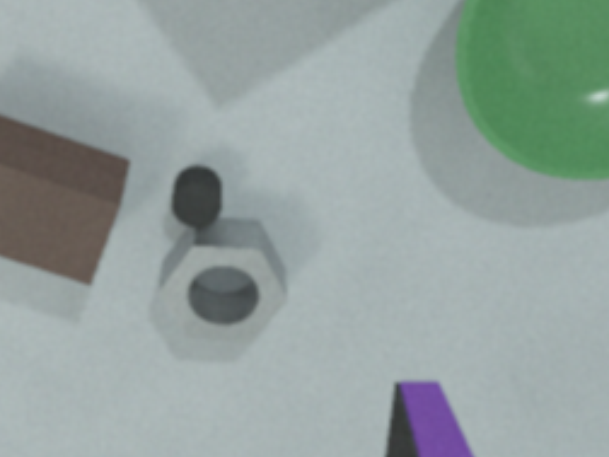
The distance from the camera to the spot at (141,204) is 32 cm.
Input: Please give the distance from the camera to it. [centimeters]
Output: 32 cm
